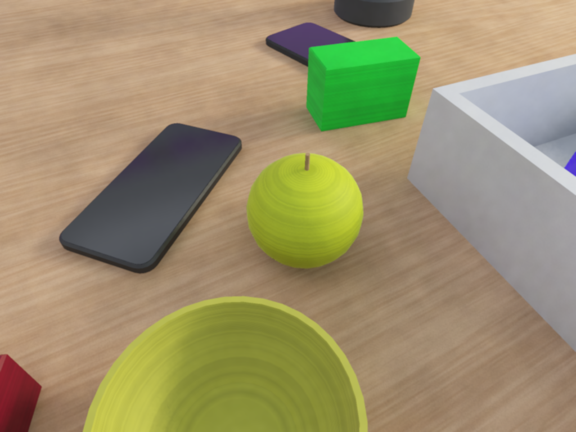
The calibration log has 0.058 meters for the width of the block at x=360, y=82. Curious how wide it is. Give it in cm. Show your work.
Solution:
Real size ≈ 5.8 cm (as stated)
Answer: 5.8 cm
